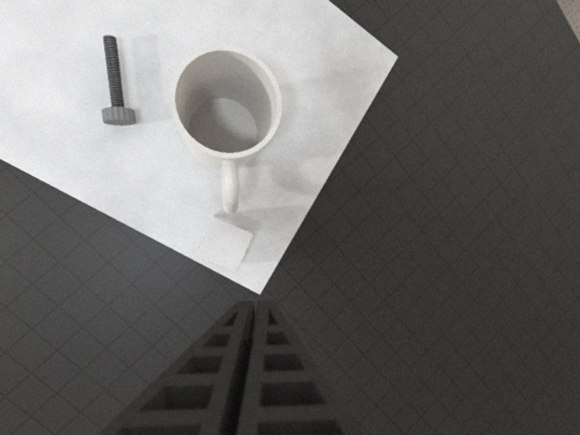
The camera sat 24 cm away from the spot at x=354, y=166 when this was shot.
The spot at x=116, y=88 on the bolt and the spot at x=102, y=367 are 17.5 cm apart.
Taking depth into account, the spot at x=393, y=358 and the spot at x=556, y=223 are 18.8 cm apart.
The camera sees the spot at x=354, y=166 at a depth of 24 cm.
